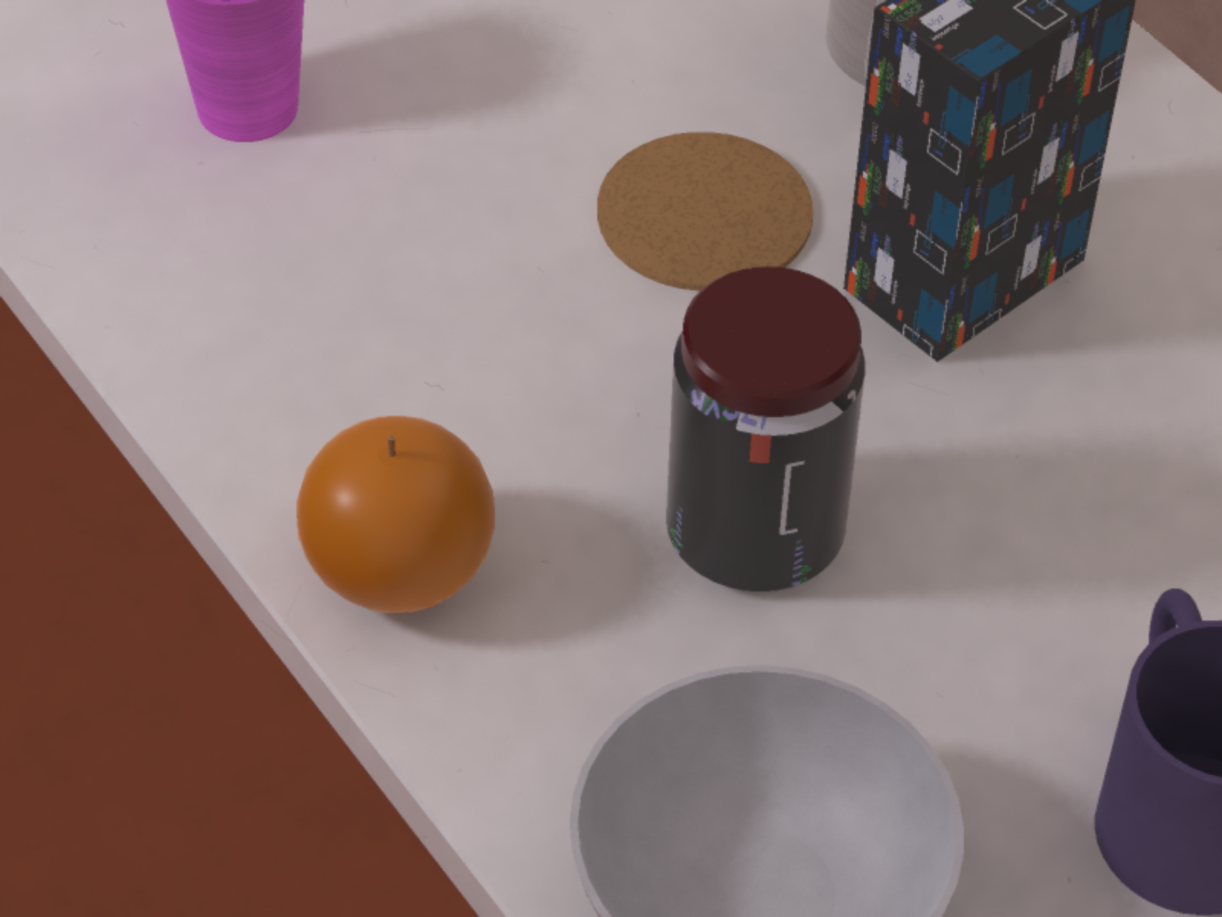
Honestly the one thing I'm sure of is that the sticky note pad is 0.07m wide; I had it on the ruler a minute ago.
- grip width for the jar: 0.07m
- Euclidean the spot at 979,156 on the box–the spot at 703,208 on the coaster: 0.18m
